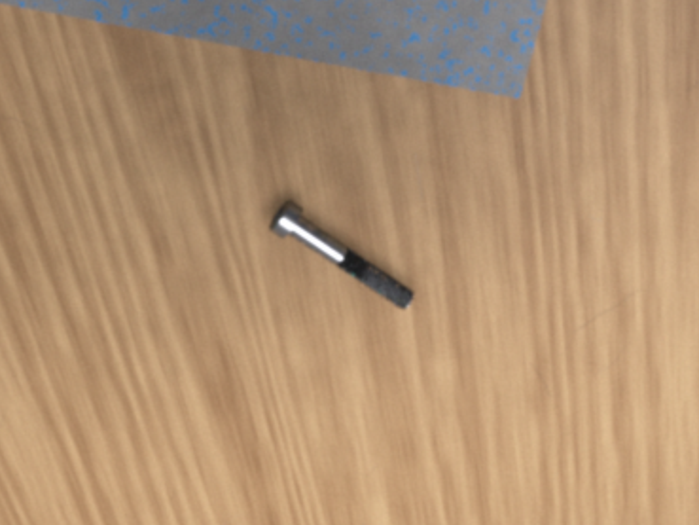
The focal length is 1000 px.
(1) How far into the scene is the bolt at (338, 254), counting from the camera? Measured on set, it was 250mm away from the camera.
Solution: 250mm
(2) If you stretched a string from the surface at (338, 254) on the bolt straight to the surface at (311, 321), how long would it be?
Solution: 27mm
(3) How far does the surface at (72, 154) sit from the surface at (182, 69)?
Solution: 37mm
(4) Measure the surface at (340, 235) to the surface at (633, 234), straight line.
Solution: 74mm
